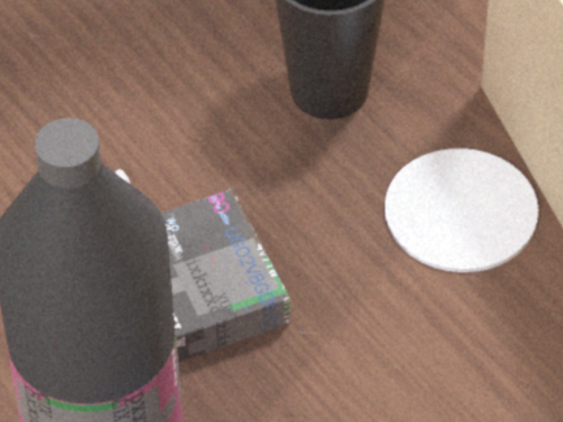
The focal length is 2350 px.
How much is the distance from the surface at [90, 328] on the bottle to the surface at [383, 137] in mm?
Approximately 408 mm.
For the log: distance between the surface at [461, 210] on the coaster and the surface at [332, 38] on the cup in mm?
About 135 mm.
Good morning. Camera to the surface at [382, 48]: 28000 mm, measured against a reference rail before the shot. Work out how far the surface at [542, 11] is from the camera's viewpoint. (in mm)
I'd estimate 1386 mm.
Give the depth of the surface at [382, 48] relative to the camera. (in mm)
That 28000 mm doesn't fit this picture. I'd estimate 1560 mm.
